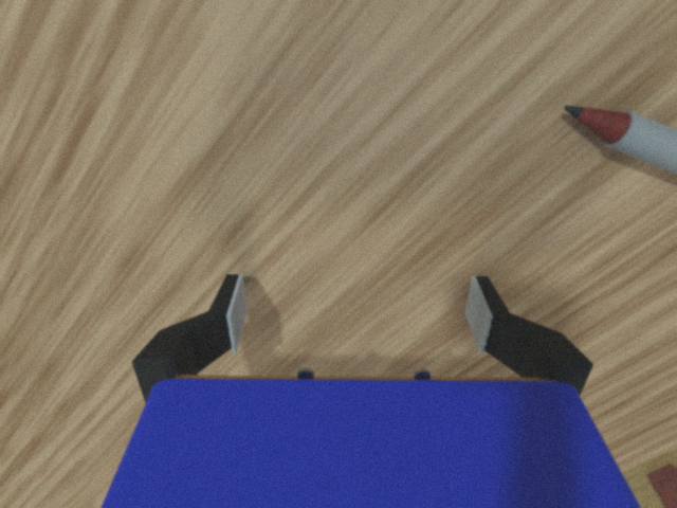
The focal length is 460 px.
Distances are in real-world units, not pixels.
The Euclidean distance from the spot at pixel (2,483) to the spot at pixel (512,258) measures 0.322 m.
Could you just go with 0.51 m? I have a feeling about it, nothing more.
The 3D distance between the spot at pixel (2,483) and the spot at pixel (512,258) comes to 0.322 m.
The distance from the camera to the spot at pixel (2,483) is 0.279 m.
